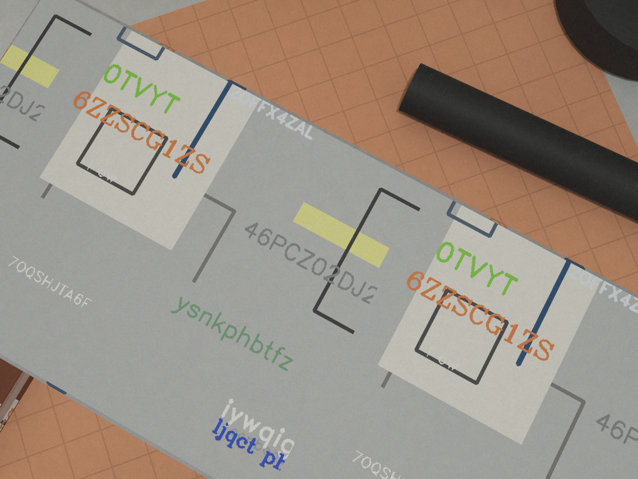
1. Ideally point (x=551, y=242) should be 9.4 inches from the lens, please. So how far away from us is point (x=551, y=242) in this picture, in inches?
About 12.9 inches.
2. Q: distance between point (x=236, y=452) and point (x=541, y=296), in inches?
About 2.3 inches.
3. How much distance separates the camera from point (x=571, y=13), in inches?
About 13 inches.
